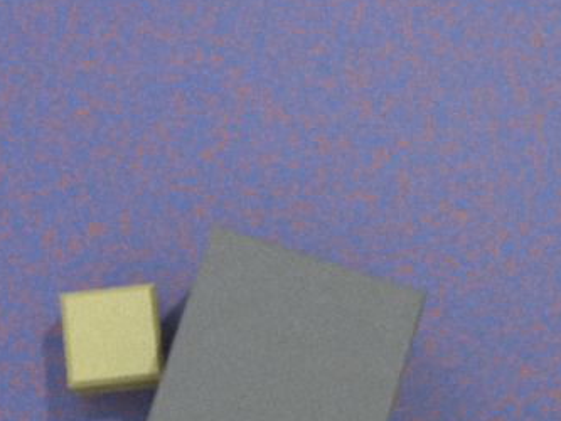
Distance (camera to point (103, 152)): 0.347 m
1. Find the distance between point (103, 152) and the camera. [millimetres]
347 mm.
